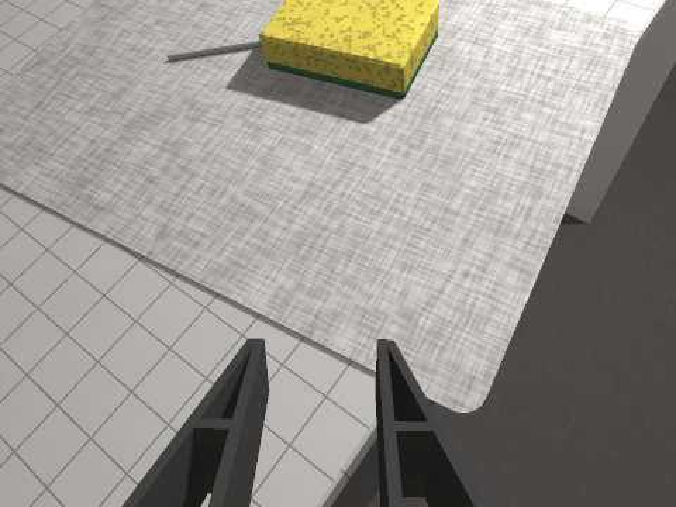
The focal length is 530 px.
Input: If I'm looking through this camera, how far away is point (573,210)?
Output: Approximately 113.5 cm.
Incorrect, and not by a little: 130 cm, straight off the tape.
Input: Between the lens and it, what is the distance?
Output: 130 cm.
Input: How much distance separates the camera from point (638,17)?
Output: Approximately 44.9 cm.
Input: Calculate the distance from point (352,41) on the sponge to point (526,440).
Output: Approximately 93.6 cm.
